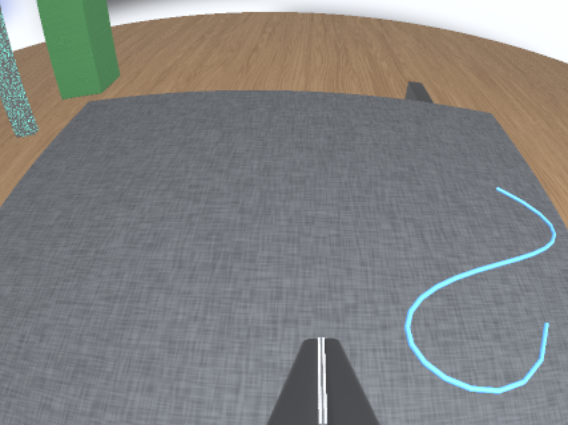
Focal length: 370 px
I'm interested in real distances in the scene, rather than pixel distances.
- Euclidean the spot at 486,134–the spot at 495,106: 211.3 cm
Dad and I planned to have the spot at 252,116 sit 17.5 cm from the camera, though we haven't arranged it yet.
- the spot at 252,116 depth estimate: 50.2 cm
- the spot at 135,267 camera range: 30.6 cm
